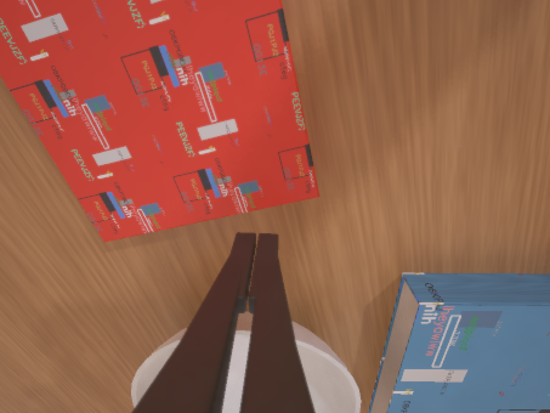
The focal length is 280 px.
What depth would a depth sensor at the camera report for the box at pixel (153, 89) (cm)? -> Estimated at 11.6 cm.
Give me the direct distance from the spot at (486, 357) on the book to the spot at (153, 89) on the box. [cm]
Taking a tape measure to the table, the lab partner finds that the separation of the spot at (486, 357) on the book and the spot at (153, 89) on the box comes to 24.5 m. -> Roughly 24.5 cm. The 24.5 m figure must have the wrong number or unit.
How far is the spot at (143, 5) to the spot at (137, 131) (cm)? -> About 4.8 cm, straight-line.
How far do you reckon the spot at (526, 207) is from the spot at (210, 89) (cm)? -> The distance is about 18.3 cm.
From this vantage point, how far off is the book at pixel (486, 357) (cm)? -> Looks like 17.7 cm.
